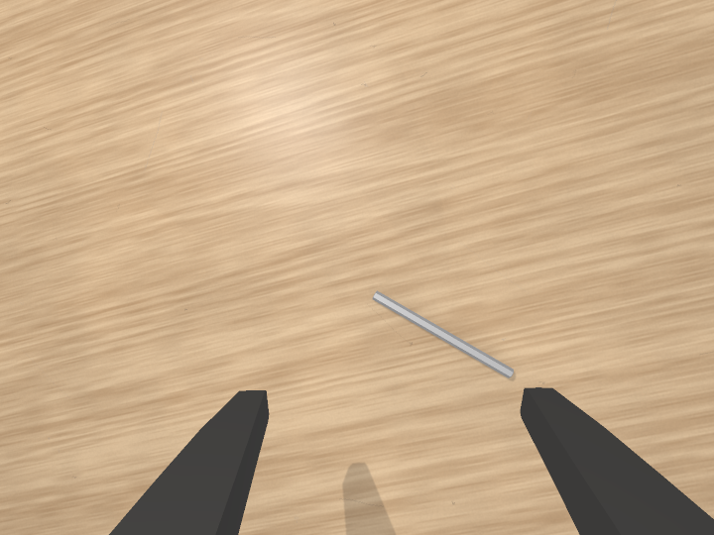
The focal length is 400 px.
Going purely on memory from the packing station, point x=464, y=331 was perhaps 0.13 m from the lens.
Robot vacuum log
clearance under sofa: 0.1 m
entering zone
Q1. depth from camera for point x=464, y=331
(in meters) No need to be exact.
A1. approximately 0.16 m

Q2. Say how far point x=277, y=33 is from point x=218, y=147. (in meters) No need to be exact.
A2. approximately 0.06 m

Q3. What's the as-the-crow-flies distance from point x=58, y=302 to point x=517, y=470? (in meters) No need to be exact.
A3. approximately 0.21 m

